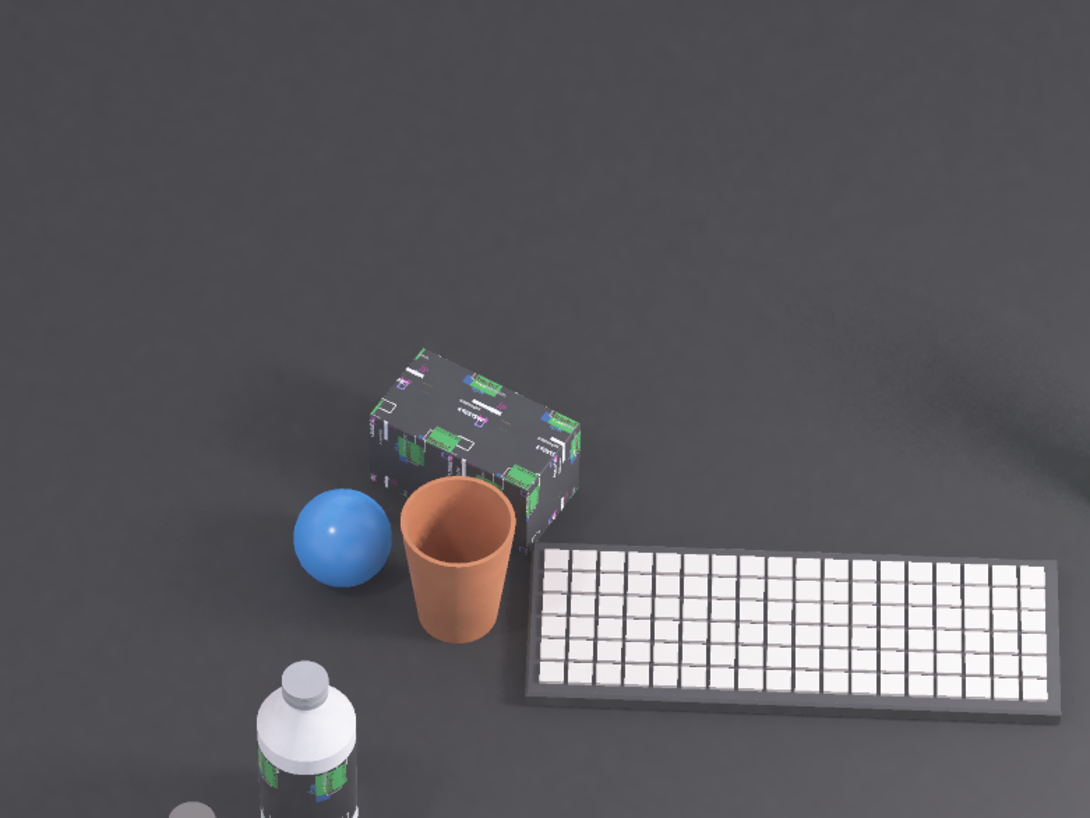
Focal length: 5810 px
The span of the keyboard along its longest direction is 0.36 m.
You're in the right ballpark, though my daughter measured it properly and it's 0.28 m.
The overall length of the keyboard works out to 0.28 m.
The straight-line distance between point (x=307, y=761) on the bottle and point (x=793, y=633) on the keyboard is 0.29 m.
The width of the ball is 0.05 m.
